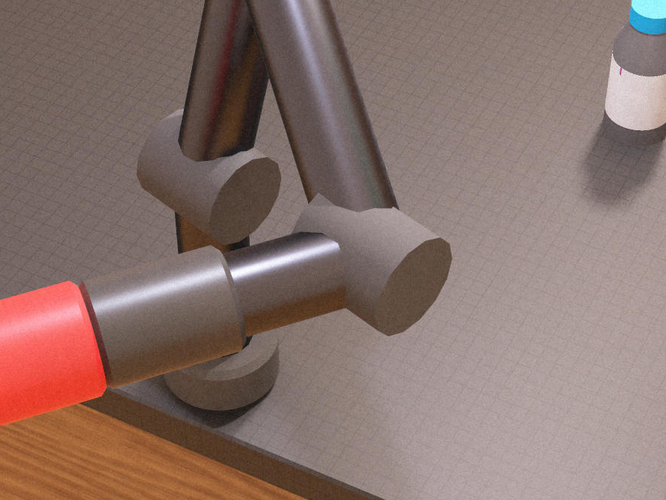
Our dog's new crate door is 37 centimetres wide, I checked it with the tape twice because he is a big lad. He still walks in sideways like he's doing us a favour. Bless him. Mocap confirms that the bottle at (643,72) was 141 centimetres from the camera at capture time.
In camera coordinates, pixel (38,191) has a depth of 143 centimetres.
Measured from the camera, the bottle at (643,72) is 141 centimetres away.
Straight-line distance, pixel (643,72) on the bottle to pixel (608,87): 5 centimetres.
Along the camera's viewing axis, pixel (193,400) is 126 centimetres out.
